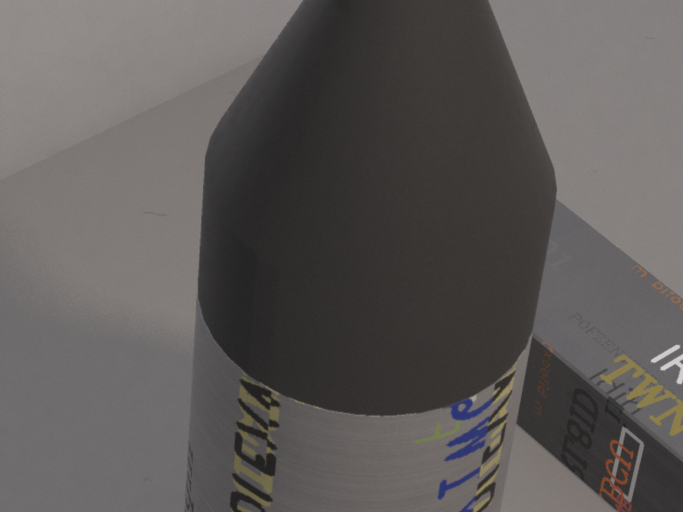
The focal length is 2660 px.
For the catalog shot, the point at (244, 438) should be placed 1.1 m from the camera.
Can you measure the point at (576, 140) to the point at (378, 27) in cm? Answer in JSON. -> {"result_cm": 35.6}
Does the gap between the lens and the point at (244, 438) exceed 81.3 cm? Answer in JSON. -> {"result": false}
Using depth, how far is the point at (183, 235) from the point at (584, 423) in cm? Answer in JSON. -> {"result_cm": 15}
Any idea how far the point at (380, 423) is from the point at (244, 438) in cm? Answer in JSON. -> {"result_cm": 3.5}
